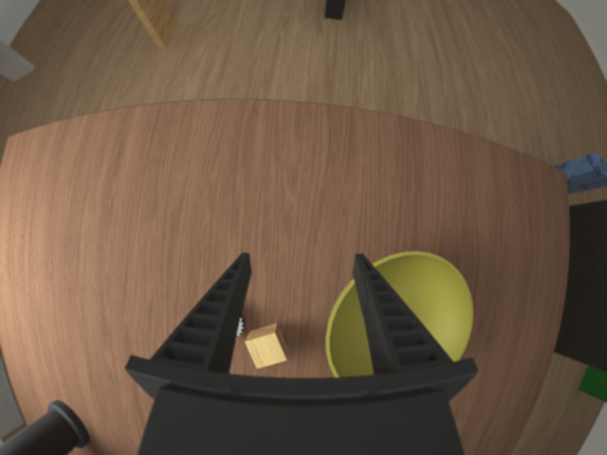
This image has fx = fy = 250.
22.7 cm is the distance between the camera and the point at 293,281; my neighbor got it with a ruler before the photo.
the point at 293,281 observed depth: 22.7 cm
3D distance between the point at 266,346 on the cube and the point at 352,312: 8.2 cm
